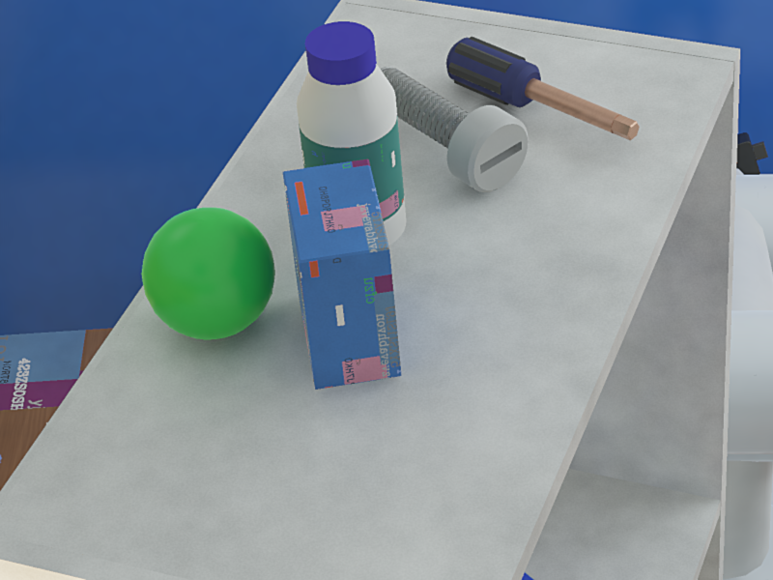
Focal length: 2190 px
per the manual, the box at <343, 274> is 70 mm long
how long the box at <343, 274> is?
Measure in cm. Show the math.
Real size ≈ 7.0 cm (from the question)
So the length is 7.0 cm.
